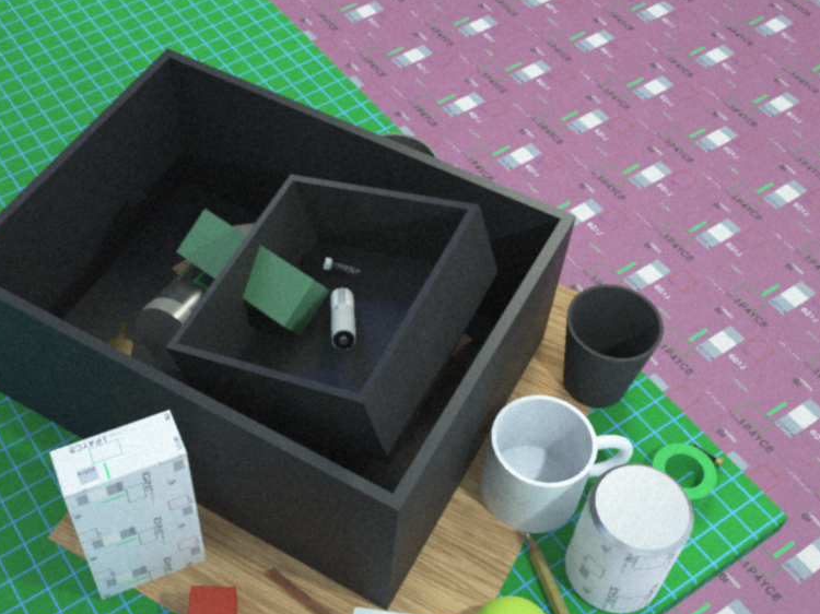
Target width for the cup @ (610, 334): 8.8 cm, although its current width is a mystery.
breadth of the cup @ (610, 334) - 7.7 cm
